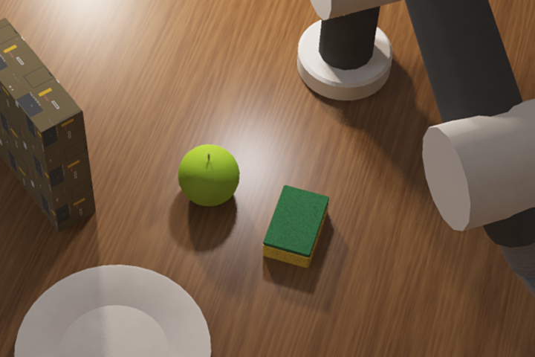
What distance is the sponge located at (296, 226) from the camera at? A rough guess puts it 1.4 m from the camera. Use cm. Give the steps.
Physical span ≈ 6.1 cm
Edges: (272, 218), (319, 234)
Span in pixels = sqrt((319 - 272)^2 + (234 - 218)^2) = 50 px
Focal length ≈ 1280 px
Distance = focal length * physical span / span in pixels = 1280 * 6.1 / 50 = 156.2 cm
